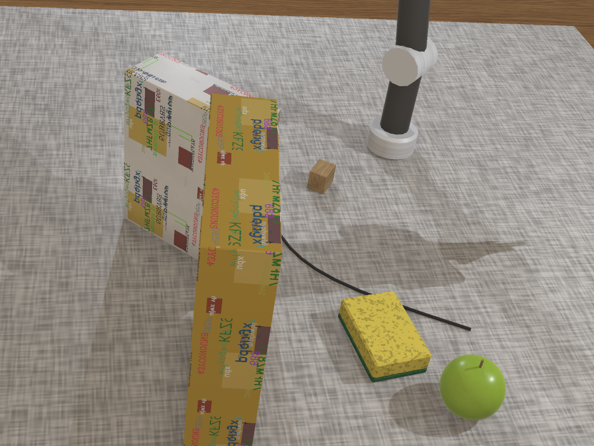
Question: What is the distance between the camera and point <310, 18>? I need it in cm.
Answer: Approximately 151.4 centimetres.

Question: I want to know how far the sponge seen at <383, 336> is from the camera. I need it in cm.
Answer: Estimated at 91.6 centimetres.

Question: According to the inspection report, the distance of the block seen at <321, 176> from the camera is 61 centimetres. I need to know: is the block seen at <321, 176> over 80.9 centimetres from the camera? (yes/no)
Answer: no

